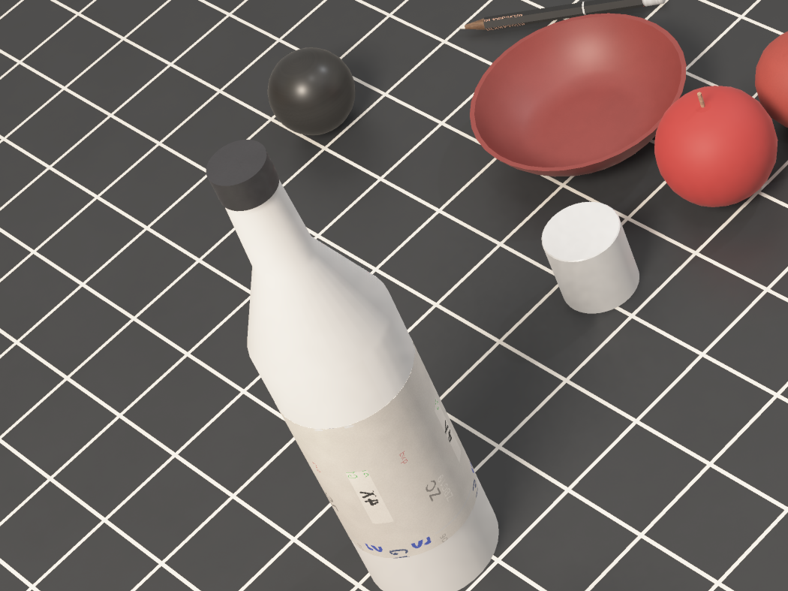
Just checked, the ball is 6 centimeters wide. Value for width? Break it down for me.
Real size = 6.0 cm (as stated)
No estimate is needed, so the answer is 6.0 cm.
